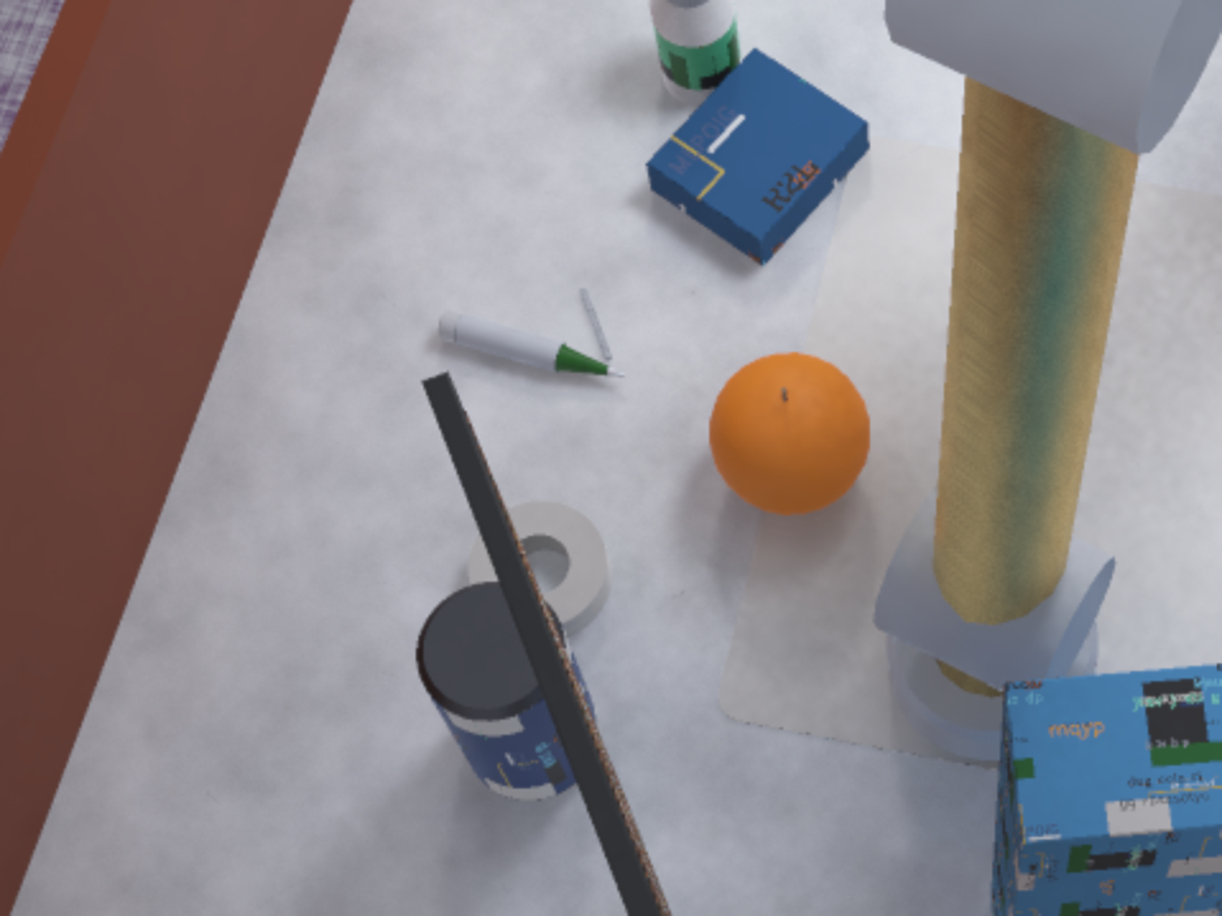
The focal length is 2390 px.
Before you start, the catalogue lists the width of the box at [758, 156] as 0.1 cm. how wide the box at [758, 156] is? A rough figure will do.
That 0.1 cm doesn't fit this picture. I'd estimate 0.1 m.
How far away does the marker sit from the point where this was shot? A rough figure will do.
~1.2 m.
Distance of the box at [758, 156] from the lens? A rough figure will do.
~1.2 m.
